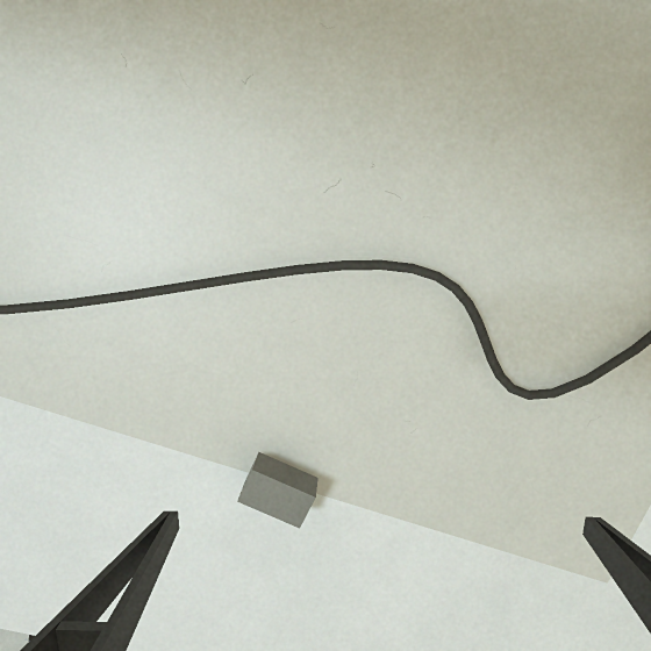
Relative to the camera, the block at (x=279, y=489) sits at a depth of 0.267 metres.
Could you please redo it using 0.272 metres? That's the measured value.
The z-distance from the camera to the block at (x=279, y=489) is 0.272 metres.
